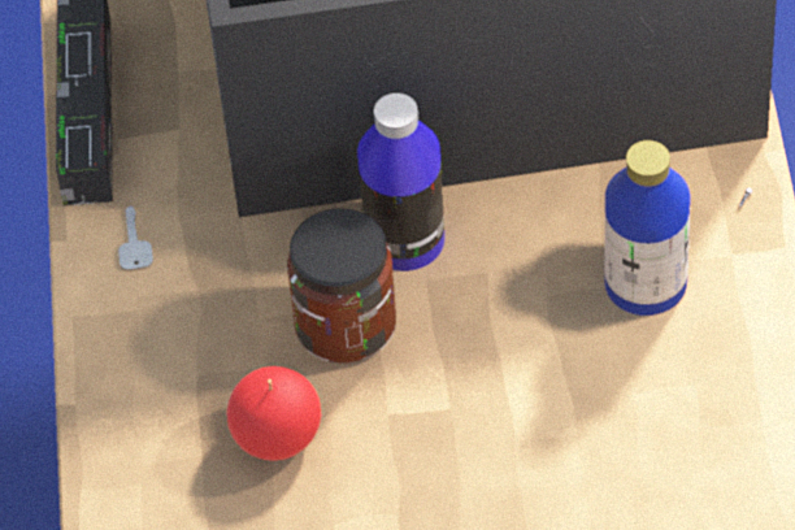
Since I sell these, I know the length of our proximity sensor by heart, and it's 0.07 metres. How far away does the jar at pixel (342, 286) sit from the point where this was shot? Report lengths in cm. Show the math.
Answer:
True span ≈ 11.2 cm
Endpoints: (335, 208), (347, 361)
Apparent span = √((347 - 335)² + (361 - 208)²) = 153 px
Focal length ≈ 3400 px
Depth = focal length × true span / apparent span = 3400 × 11.2 / 153 = 248.9 cm
